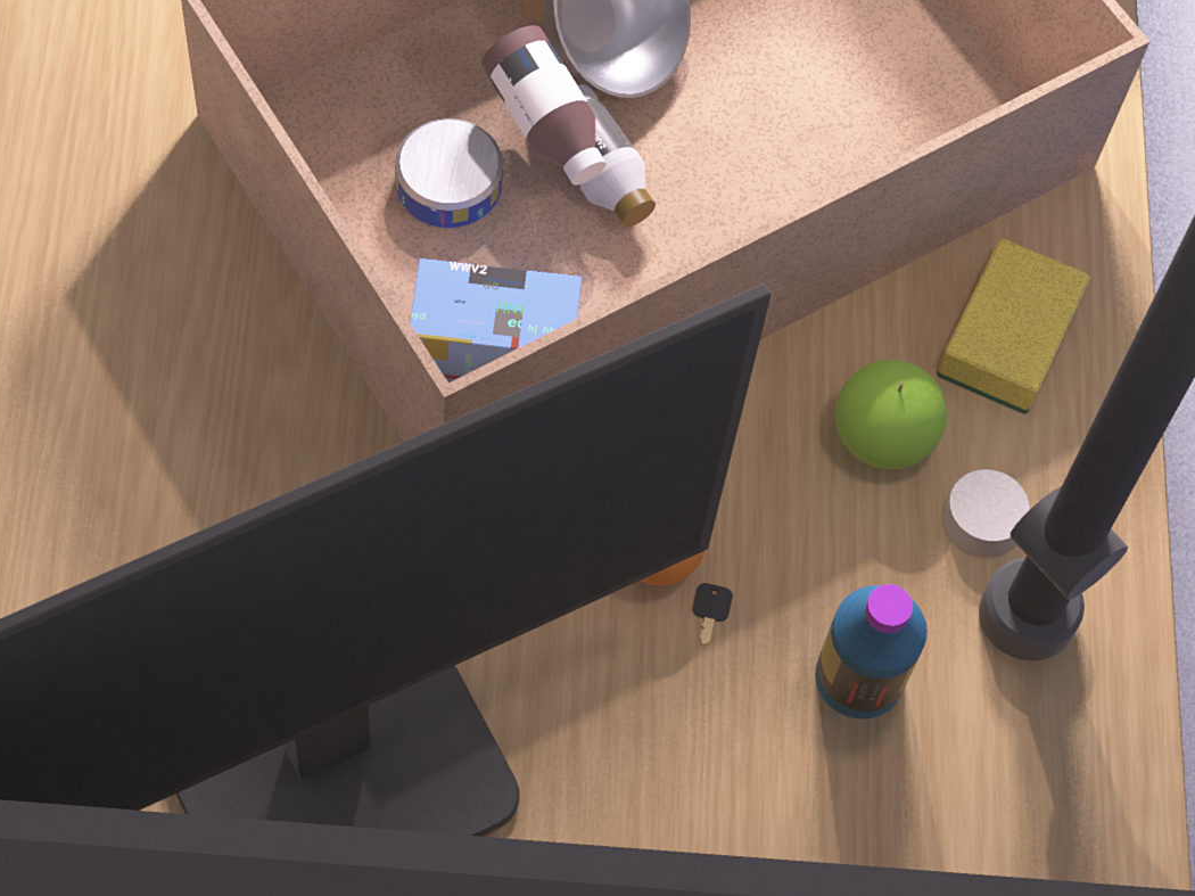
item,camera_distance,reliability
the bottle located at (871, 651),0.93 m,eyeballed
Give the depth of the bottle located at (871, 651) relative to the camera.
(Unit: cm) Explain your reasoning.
Actual size ≈ 6.3 cm
Opposite edges: (827, 633), (914, 668)
Apparent size = √((914 − 827)² + (668 − 633)²) = 94 px
Focal length ≈ 2500 px
Distance = focal length × actual size ÷ apparent size = 2500 × 6.3 ÷ 94 = 167.6 cm
